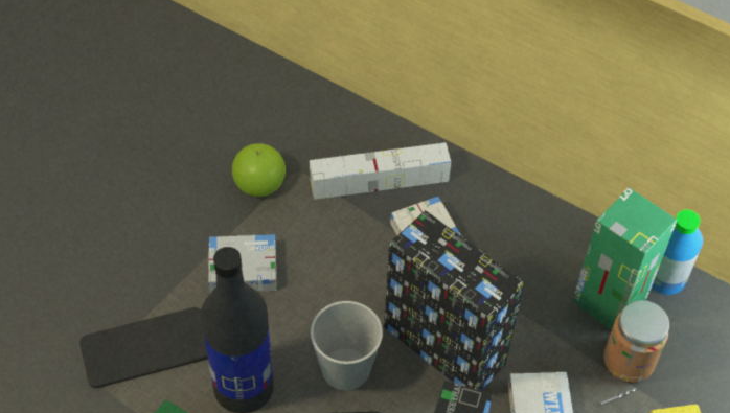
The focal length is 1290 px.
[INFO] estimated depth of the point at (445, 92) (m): 2.11
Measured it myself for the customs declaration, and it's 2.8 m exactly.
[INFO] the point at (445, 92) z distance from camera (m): 2.8
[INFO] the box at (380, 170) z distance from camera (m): 2.36
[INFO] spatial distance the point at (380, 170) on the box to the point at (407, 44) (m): 0.49
